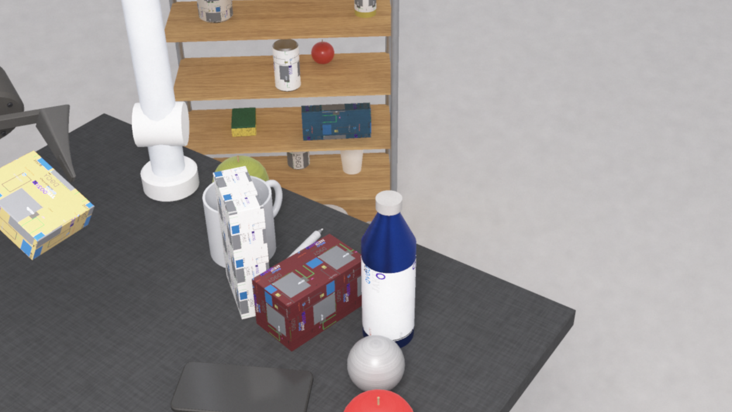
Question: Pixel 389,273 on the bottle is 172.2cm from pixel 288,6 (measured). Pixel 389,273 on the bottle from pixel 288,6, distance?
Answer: 172.2cm

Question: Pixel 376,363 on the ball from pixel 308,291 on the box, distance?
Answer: 15cm

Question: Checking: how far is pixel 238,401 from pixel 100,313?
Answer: 28.9cm

